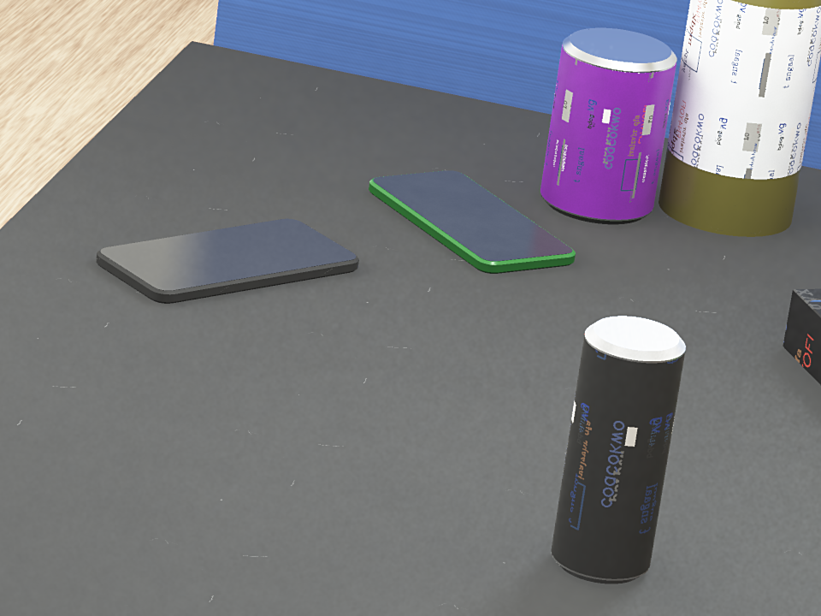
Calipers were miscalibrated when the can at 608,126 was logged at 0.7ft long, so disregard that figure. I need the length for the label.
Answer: ~0.4ft.
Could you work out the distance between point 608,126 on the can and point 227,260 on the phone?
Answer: ~0.9ft.
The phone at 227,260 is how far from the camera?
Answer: ~8.5ft.
